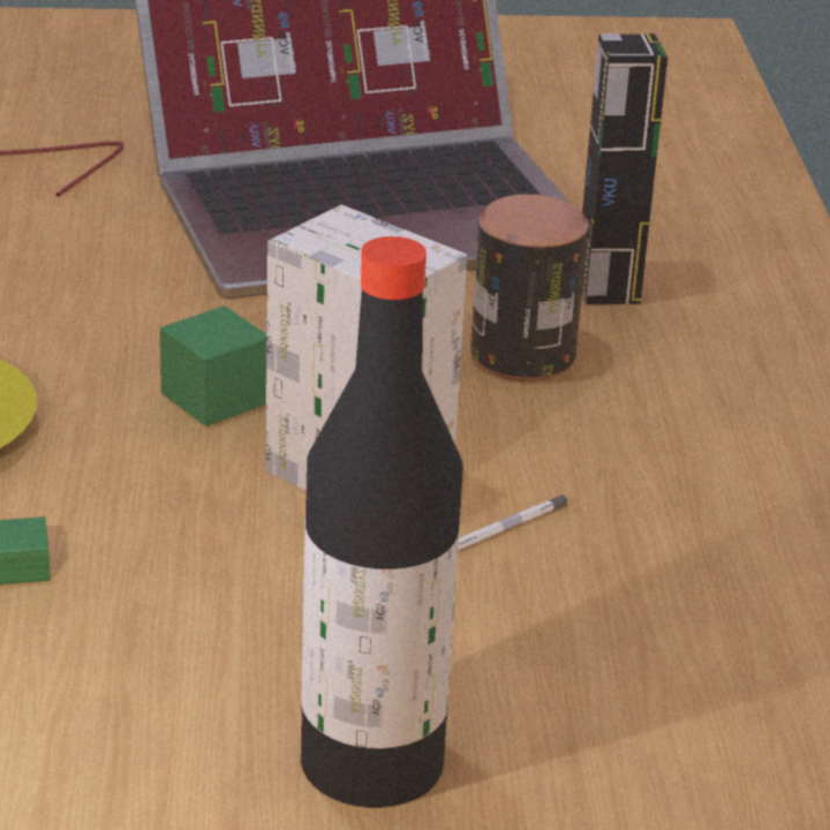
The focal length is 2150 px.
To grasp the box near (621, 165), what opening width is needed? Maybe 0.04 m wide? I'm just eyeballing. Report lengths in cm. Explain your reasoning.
Depth ≈ 152.4 cm
Endpoints: (587, 166), (655, 172)
Apparent size = √((655 − 587)² + (172 − 166)²) = 68 px
True size = depth × apparent size ÷ focal length = 152.4 × 68 ÷ 2150 = 4.8 cm
